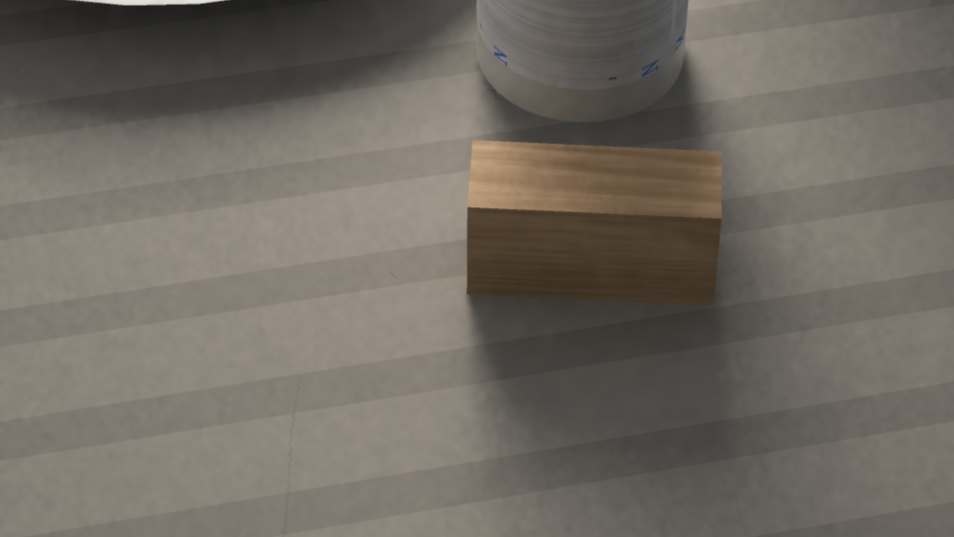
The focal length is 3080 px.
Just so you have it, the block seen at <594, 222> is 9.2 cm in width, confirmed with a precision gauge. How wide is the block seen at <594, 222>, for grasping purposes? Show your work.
Real size ≈ 9.2 cm (from the question)
So the width is 9.2 cm.
